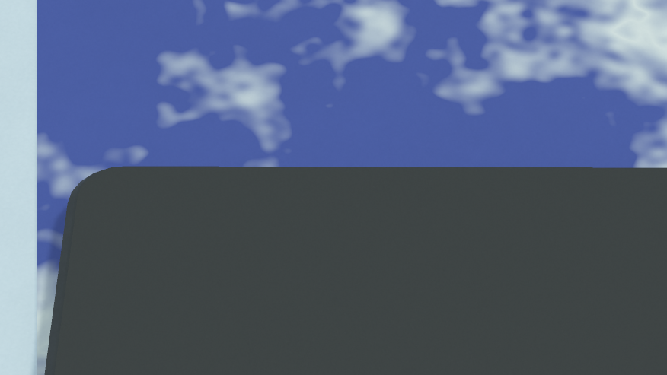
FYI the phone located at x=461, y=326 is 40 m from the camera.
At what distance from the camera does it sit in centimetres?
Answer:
Roughly 40.1 cm. The 40 m figure must have the wrong number or unit.
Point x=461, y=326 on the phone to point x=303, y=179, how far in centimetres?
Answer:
Approx. 4.6 cm.
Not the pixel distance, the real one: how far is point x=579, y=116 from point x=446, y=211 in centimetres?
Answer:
Approx. 4.5 cm.
